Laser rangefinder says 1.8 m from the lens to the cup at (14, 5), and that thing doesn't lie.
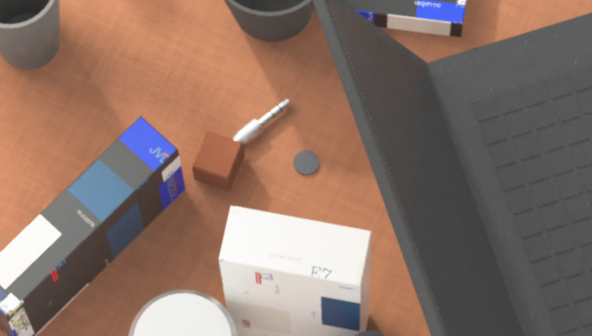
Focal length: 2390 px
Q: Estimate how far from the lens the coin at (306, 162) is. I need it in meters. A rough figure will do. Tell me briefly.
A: Depth: 1.8 m.
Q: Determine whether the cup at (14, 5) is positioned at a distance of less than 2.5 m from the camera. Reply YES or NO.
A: YES.
